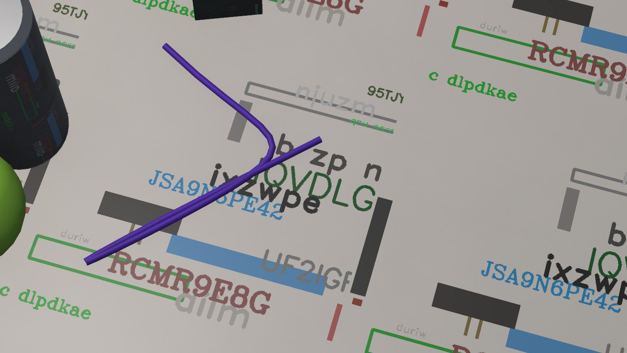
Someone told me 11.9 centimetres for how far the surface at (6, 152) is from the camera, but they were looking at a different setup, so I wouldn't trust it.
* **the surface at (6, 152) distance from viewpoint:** 80.4 centimetres.
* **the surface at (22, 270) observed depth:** 80.8 centimetres.
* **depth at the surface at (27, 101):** 75.8 centimetres.
